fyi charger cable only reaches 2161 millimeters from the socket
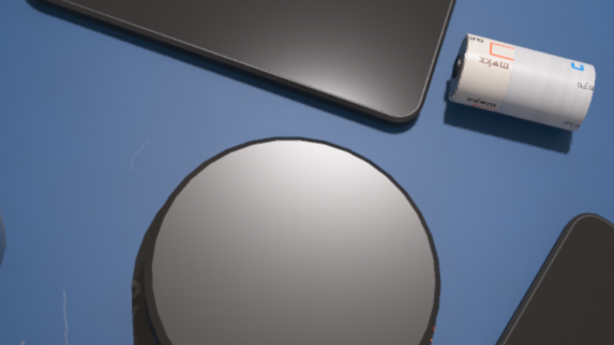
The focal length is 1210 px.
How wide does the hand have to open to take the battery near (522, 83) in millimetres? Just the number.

25

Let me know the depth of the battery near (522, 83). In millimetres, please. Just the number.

452

